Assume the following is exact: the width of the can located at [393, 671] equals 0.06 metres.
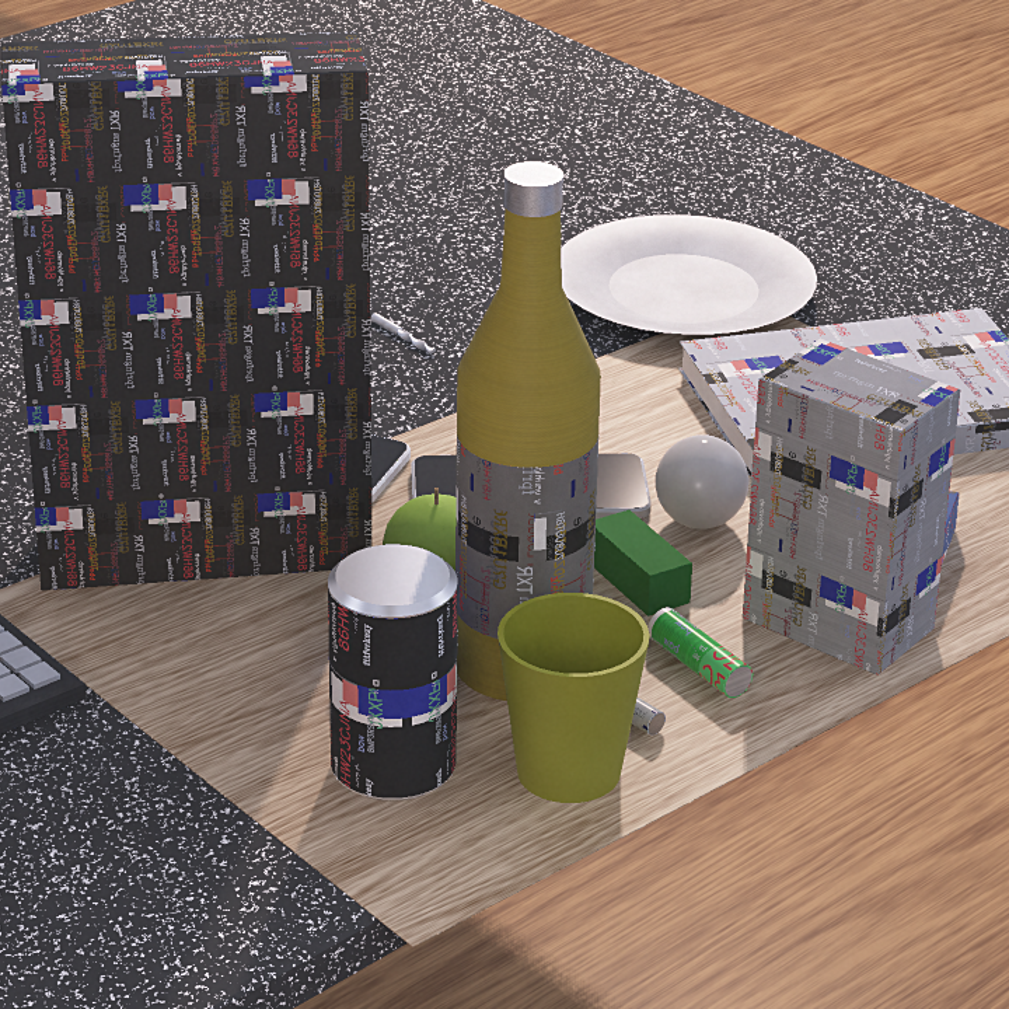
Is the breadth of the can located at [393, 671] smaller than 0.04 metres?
no
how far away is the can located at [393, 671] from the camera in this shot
roughly 1.39 metres
